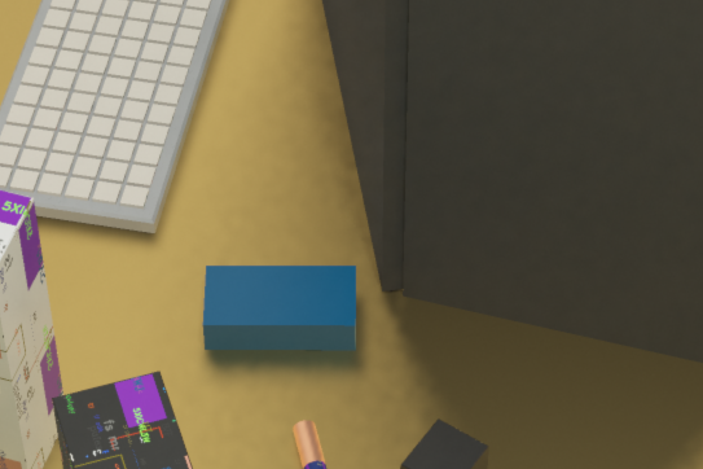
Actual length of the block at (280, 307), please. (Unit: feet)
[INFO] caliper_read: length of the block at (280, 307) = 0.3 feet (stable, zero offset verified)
0.3 feet

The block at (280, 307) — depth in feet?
5 feet

